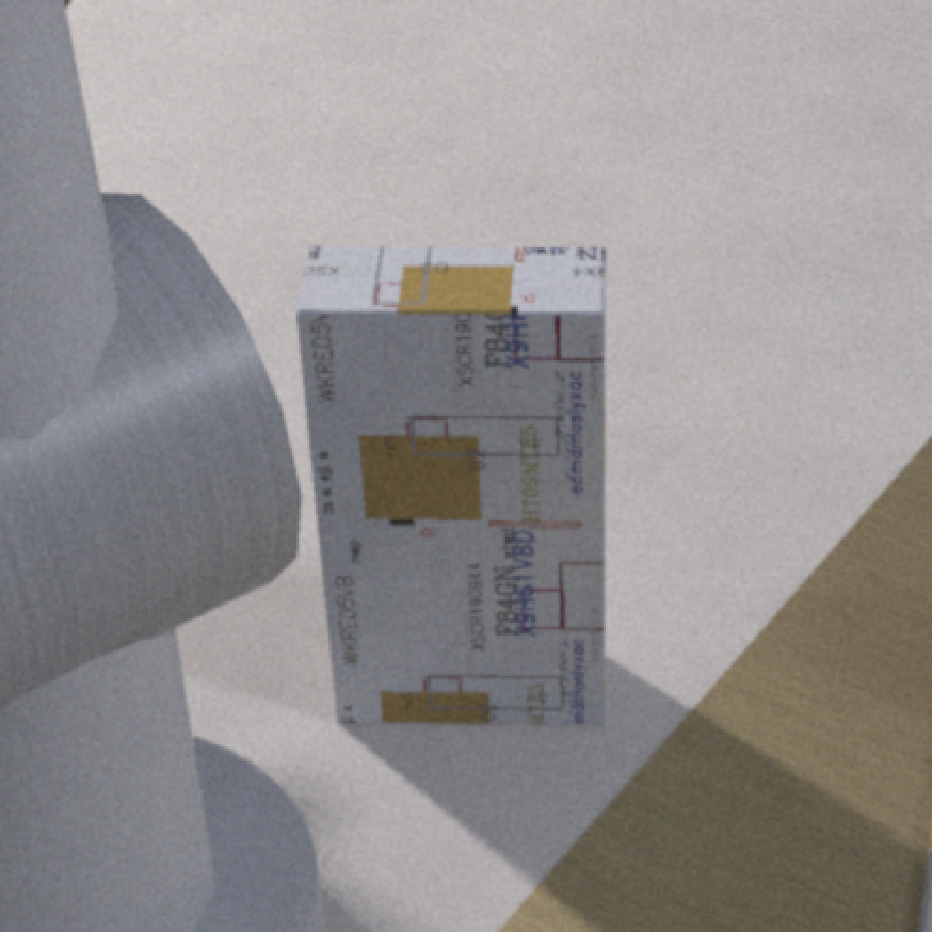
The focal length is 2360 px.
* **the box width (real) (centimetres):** 9
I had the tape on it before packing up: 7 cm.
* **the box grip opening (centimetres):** 7
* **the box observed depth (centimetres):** 57
